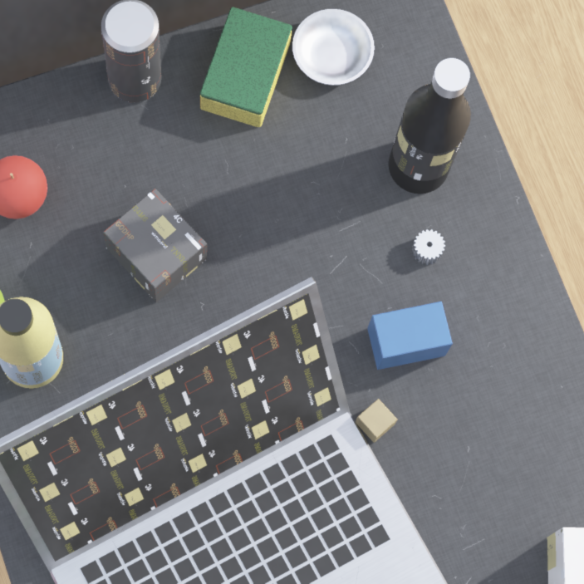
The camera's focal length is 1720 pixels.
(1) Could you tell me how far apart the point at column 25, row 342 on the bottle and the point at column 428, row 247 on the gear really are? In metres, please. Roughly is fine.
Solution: The distance is about 0.4m.
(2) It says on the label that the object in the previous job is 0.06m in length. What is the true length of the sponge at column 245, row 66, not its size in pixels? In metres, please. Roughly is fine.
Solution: Maybe 0.1m.
